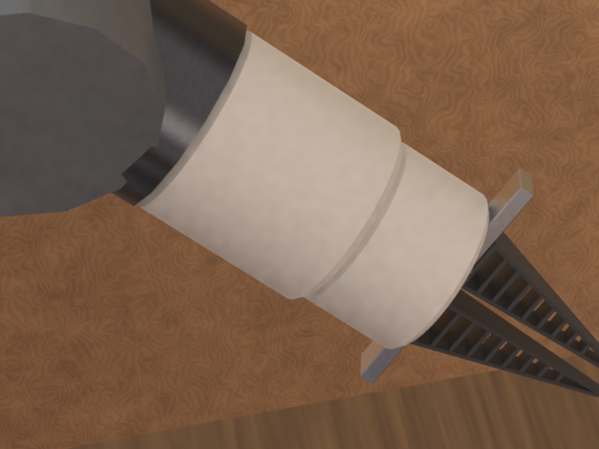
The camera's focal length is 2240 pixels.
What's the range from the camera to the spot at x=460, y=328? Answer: Roughly 32.1in from the viewpoint.
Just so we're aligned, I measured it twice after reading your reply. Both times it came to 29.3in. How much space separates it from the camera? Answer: It's 29.3in away.
